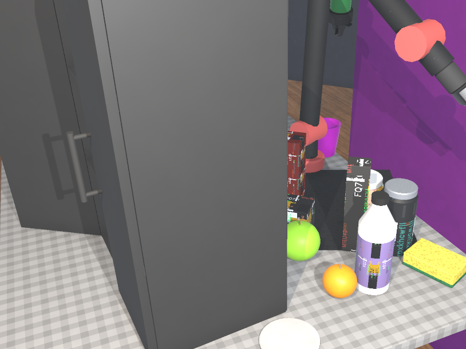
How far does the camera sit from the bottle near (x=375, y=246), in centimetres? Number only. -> 93
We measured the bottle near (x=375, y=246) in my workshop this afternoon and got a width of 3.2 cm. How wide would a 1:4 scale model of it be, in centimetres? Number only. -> 0.8
